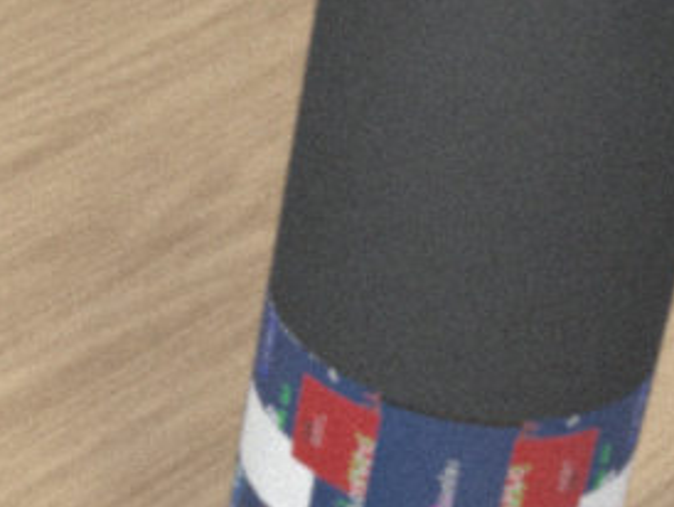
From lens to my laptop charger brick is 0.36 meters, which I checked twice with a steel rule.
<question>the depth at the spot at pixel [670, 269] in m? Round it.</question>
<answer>0.69 meters.</answer>
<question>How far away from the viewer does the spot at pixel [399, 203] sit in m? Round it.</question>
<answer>0.66 meters.</answer>
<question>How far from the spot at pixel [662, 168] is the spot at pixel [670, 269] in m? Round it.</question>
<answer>0.03 meters.</answer>
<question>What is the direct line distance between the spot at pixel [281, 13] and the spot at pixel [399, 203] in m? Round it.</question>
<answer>0.54 meters.</answer>
